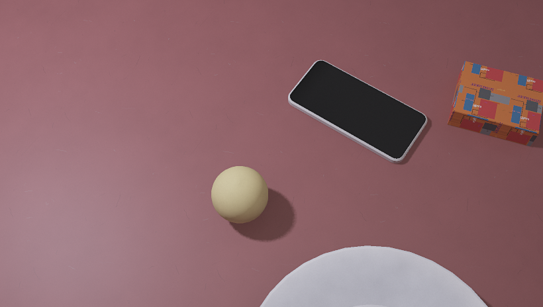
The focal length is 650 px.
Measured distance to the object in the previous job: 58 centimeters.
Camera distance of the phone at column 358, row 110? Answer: 71 centimeters
